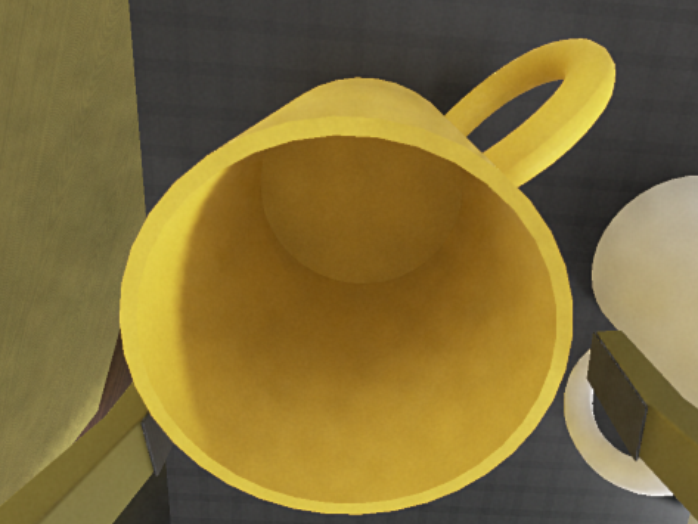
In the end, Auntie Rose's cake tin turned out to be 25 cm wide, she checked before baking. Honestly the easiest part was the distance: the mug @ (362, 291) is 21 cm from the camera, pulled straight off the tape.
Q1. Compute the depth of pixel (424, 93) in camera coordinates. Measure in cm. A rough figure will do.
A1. About 19 cm.

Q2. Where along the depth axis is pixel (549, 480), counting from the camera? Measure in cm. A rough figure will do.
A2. About 26 cm.

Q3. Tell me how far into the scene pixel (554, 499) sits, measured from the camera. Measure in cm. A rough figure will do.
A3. About 26 cm.

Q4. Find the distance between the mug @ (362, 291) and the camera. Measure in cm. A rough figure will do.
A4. 21 cm.

